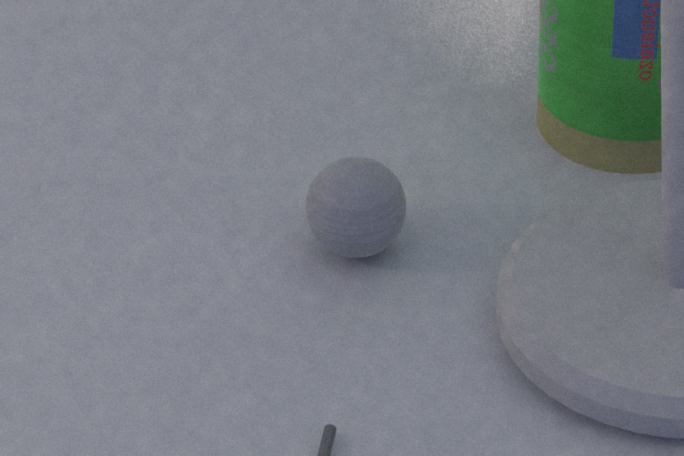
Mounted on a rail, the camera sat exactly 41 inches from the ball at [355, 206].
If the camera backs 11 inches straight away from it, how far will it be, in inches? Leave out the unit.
52
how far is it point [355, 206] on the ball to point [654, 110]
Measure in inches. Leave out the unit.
6.1
